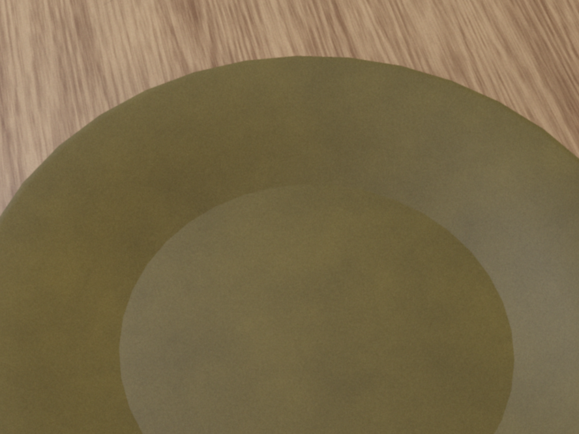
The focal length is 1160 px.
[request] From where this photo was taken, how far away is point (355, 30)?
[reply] 0.553 m
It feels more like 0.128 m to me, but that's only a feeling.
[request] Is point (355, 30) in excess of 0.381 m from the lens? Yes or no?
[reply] yes
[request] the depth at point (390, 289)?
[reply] 0.461 m
